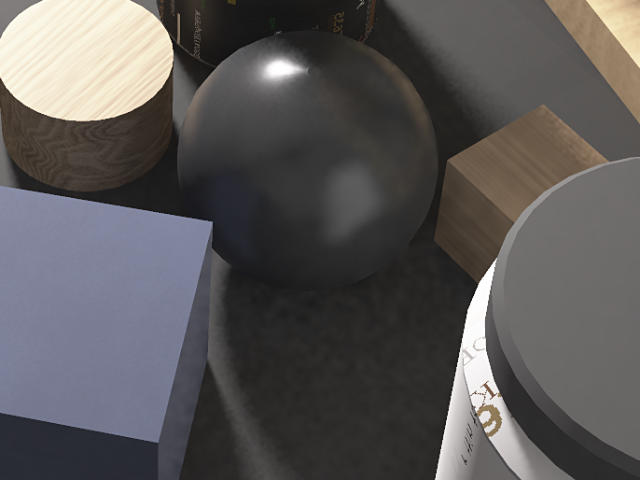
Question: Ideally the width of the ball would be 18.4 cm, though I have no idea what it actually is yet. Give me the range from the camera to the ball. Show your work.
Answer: True span ≈ 6.1 cm
Endpoints: (213, 226), (413, 86)
Apparent span = √((413 - 213)² + (226 - 86)²) = 244 px
Focal length ≈ 2040 px
Depth = focal length · true span / apparent span = 2040 · 6.1 / 244 = 51.0 cm
